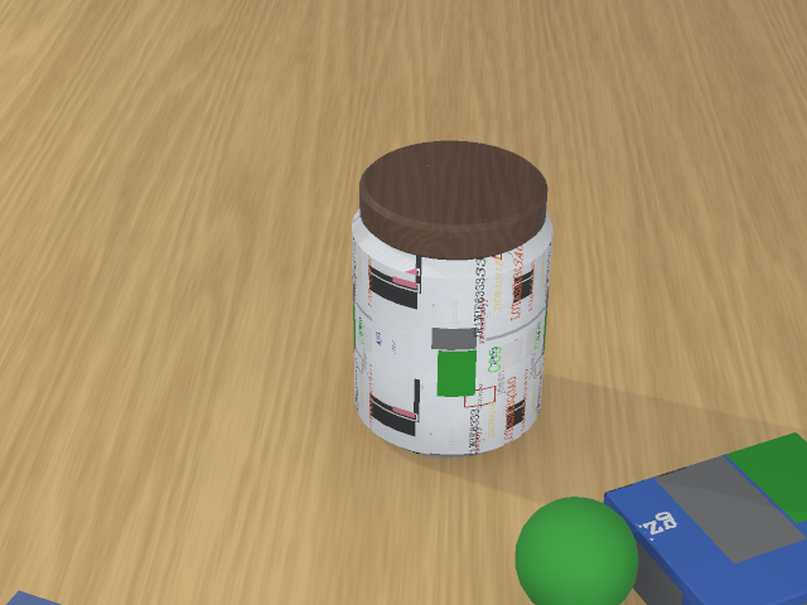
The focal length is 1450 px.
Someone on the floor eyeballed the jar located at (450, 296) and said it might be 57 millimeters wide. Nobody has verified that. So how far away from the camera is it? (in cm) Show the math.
Physical size ~ 7.6 cm
Edge pixels: (353, 299), (547, 299)
Size in the image = 547 - 353 = 194 px
Depth = focal length * physical size / size in the image = 1450 * 7.6 / 194 = 56.8 cm
